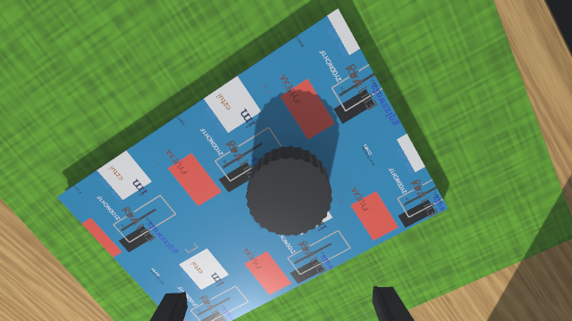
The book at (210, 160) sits 22.8 cm from the camera.
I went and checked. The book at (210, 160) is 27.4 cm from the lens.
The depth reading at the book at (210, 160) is 27.4 cm.
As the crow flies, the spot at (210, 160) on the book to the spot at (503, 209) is 23.9 cm.
